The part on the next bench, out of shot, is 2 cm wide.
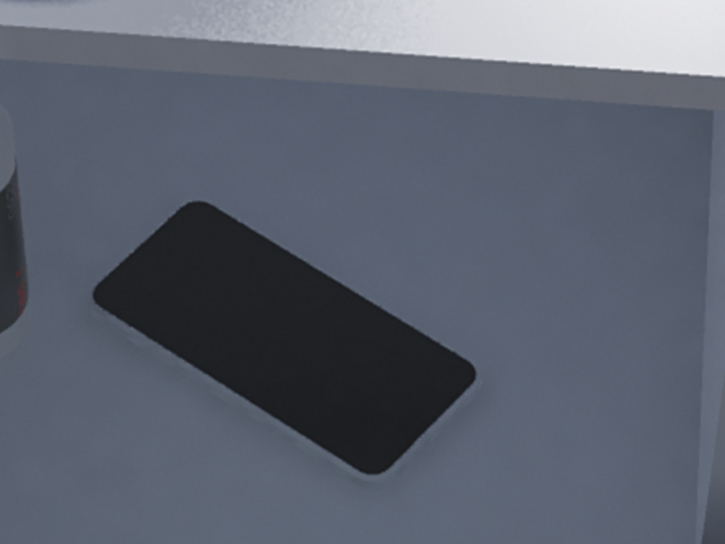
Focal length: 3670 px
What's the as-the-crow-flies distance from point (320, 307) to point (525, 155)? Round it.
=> About 13 cm.
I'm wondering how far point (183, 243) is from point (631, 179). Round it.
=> About 19 cm.
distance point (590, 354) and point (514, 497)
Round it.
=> About 8 cm.
